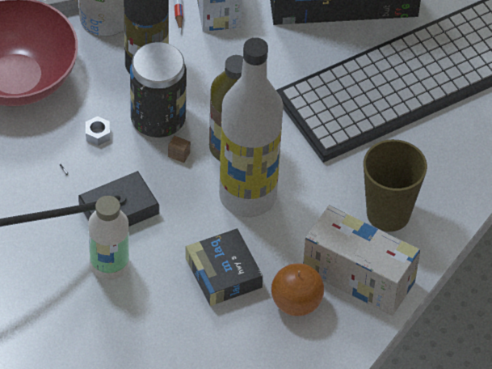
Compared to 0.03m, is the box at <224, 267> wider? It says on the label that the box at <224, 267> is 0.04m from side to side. Yep
